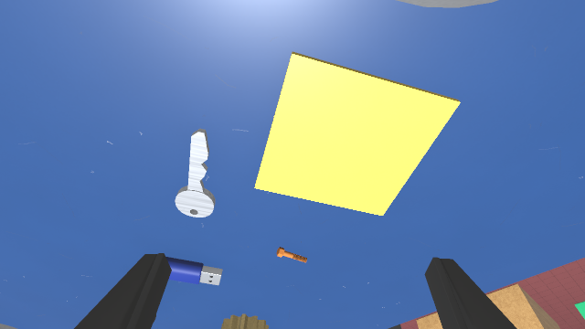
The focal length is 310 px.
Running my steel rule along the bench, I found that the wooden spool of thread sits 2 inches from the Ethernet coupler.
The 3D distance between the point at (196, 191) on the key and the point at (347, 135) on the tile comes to 3 inches.
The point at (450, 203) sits 6 inches from the camera.
